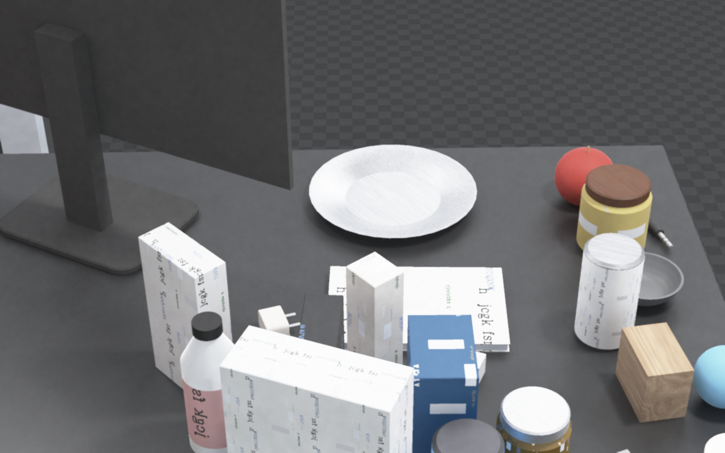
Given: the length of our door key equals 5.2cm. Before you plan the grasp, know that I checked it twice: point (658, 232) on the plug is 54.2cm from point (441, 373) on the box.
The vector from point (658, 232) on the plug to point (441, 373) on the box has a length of 54.2cm.
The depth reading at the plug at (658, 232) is 159.1cm.
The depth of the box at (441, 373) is 116cm.
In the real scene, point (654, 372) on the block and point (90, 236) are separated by 72.2cm, point to point.
